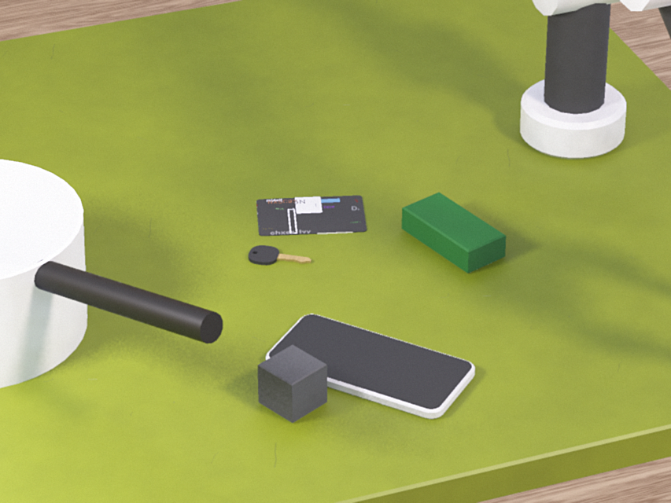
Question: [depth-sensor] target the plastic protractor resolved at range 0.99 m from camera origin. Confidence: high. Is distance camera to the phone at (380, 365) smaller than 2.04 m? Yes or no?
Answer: Yes

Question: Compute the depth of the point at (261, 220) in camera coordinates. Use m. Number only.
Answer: 1.94

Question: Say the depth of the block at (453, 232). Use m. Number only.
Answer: 1.88

